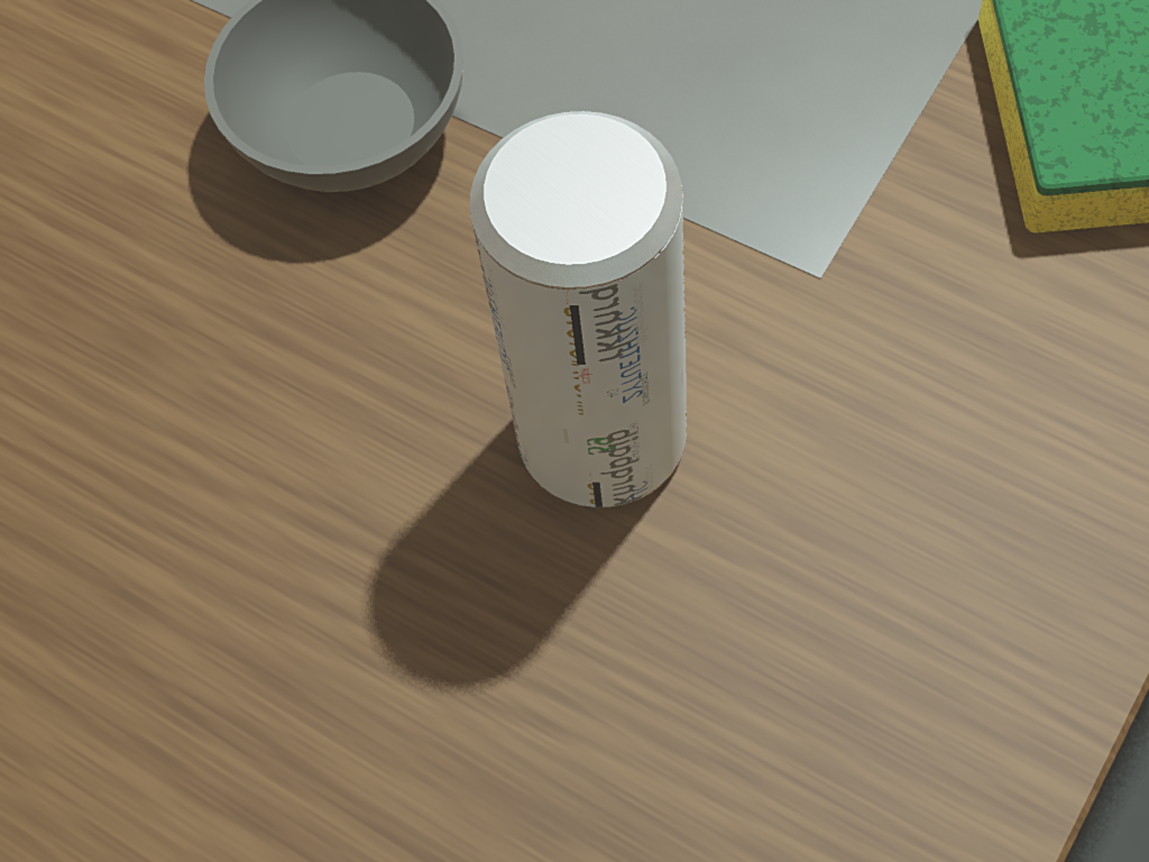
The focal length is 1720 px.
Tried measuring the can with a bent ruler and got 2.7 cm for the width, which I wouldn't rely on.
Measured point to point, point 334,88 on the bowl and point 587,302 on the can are 22.5 cm apart.
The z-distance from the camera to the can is 42 cm.
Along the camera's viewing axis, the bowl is 60.8 cm out.
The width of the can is 5.1 cm.
